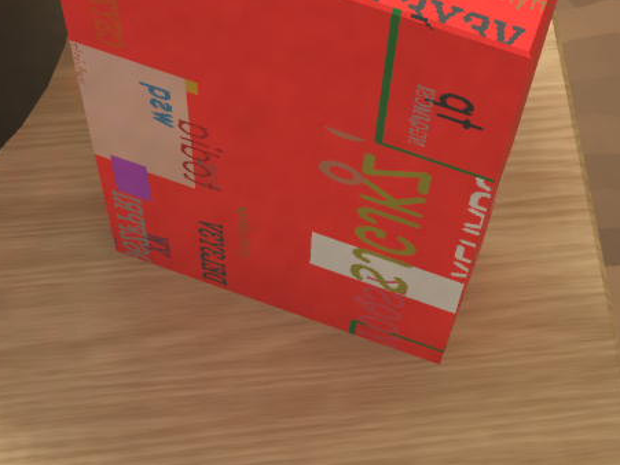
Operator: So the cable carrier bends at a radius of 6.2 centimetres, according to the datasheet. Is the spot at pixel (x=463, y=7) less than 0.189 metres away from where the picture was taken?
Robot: nope
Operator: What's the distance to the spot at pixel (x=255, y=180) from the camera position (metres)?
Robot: 0.363
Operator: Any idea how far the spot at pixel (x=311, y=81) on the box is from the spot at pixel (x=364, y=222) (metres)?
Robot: 0.058
